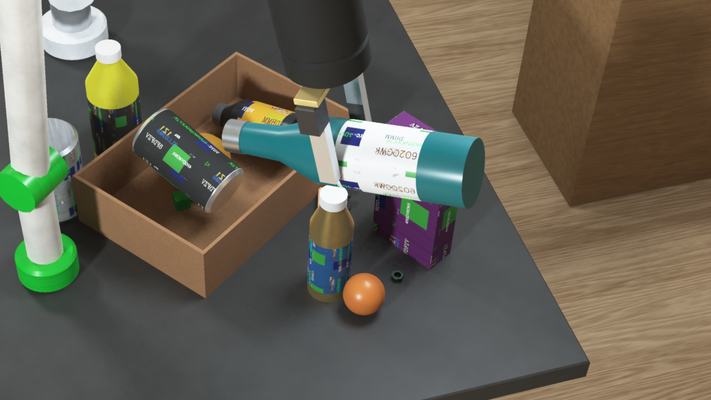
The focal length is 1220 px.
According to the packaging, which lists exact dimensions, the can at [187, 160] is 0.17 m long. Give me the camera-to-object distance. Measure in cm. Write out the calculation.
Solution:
True span = 17.0 cm, as given
Endpoints: (144, 123), (231, 196)
Span in the image = sqrt((231 - 144)^2 + (196 - 123)^2) = 114 px
Distance = focal length * true span / span in the image = 1220 * 17.0 / 114 = 181.9 cm
